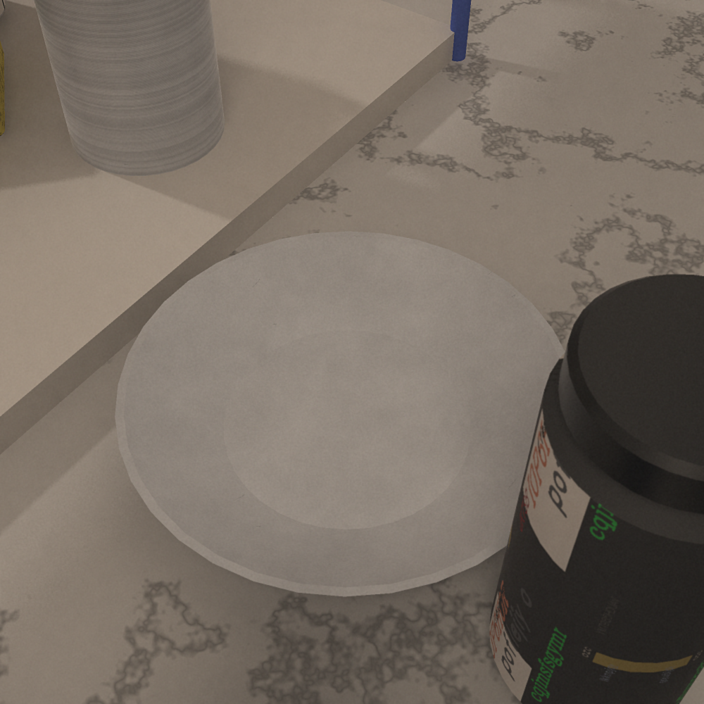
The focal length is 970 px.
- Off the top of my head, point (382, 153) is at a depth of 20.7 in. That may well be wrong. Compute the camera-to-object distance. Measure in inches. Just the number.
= 18.5
